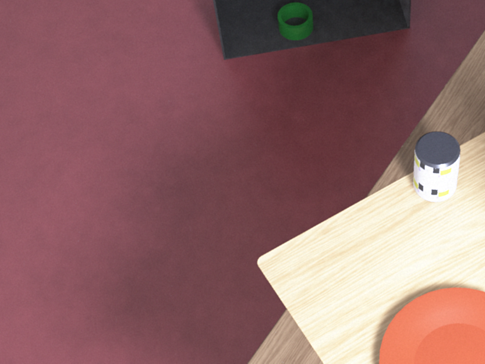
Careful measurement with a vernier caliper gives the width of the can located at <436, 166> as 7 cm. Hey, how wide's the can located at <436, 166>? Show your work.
Actual span ≈ 7.0 cm (from the question)
So the width is 7.0 cm.
